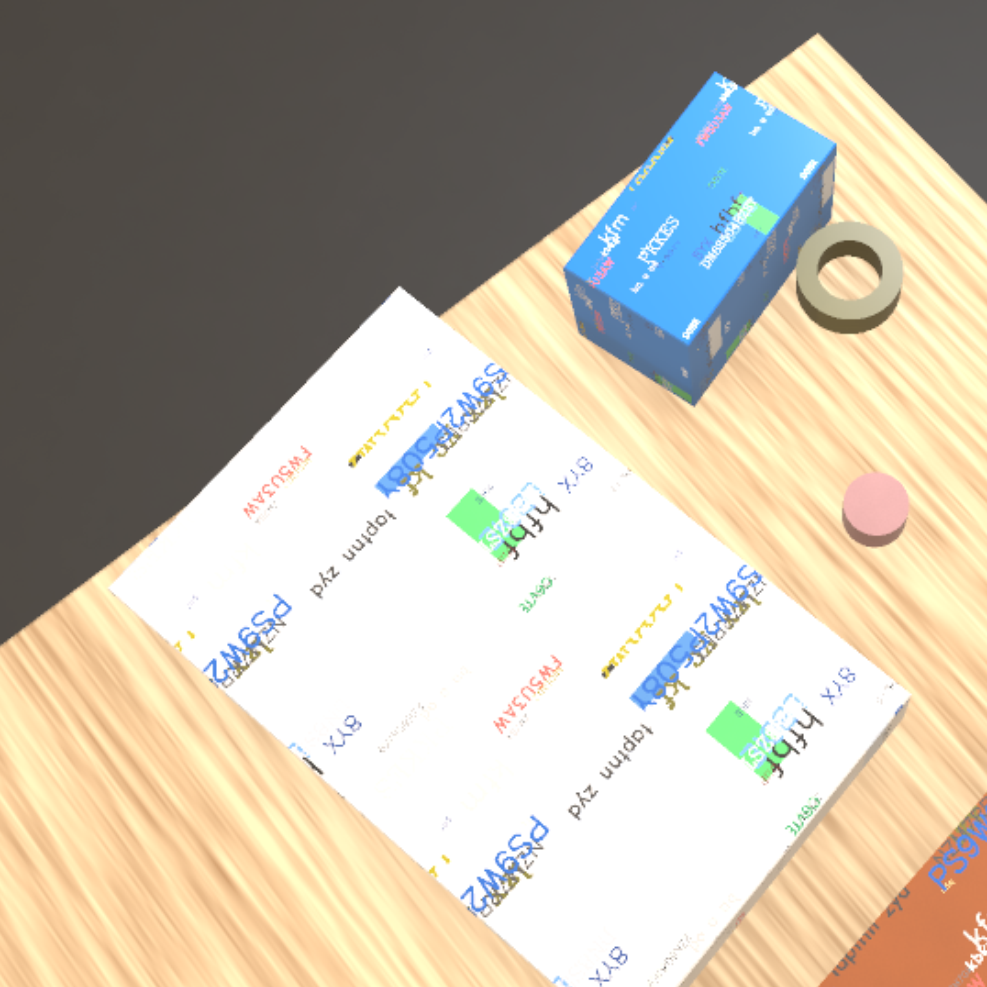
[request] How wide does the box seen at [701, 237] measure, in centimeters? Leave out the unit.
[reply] 9
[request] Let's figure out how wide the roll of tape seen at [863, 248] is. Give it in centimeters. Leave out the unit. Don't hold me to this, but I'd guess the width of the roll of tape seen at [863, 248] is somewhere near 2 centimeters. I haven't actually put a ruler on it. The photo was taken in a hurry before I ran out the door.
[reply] 5.1
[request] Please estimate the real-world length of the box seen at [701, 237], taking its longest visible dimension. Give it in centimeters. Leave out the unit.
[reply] 13.9
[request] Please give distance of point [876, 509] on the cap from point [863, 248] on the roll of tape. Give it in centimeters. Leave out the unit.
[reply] 13.7
